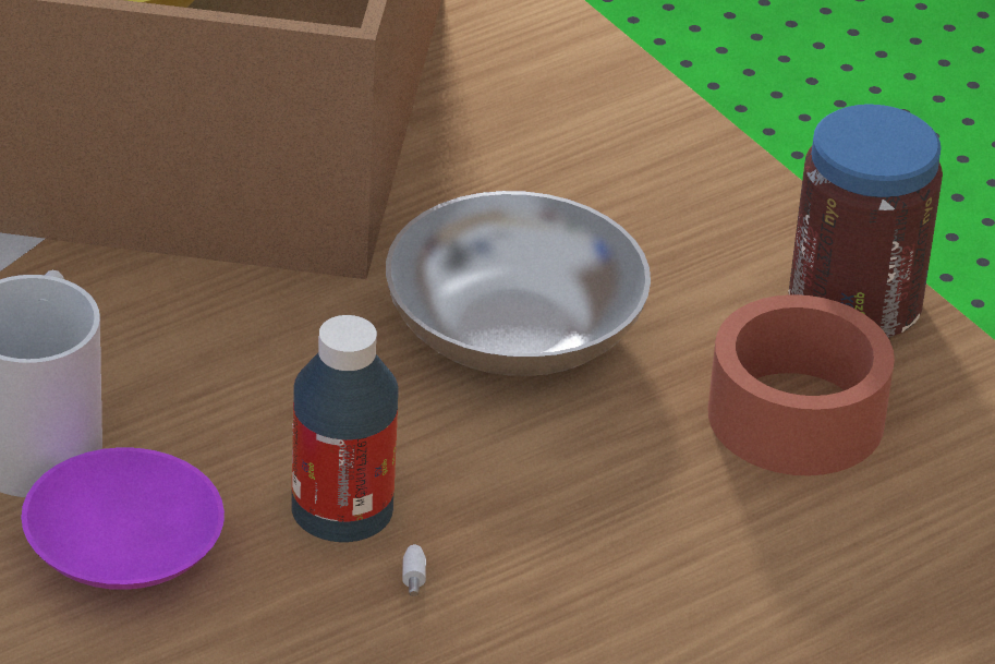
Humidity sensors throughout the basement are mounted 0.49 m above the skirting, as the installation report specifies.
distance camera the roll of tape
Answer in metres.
2.07 m.

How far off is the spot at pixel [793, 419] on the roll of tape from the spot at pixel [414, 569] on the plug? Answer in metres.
0.23 m.

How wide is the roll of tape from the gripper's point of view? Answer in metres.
0.1 m.

